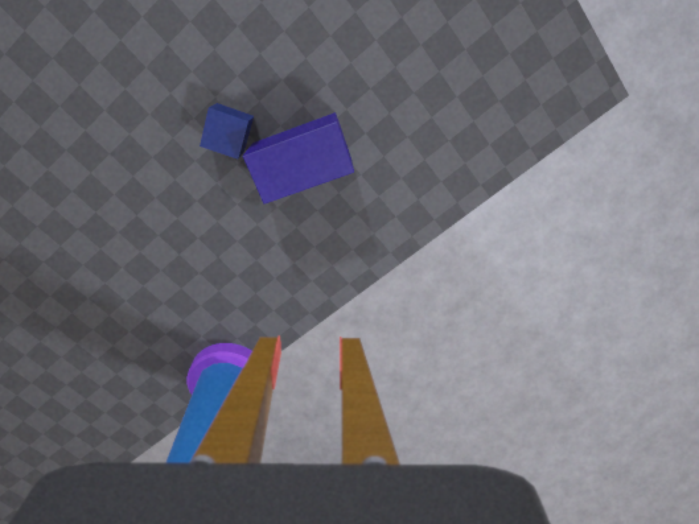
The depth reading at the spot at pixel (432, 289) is 149.7cm.
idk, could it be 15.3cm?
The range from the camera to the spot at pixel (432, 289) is 149.7cm.
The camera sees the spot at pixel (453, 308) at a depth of 152.9cm.
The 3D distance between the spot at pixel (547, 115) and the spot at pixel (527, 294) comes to 116.5cm.
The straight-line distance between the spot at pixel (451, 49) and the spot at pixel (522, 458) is 178.8cm.
